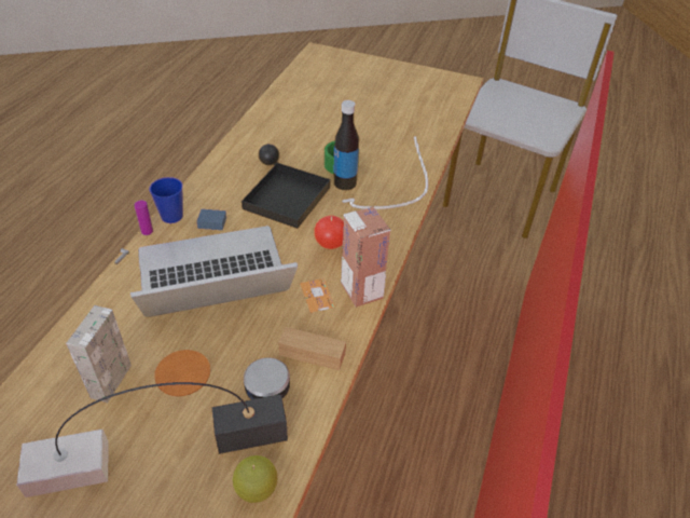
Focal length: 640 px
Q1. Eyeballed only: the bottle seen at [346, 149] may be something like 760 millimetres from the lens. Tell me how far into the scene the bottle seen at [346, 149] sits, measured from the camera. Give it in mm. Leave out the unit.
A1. 1529

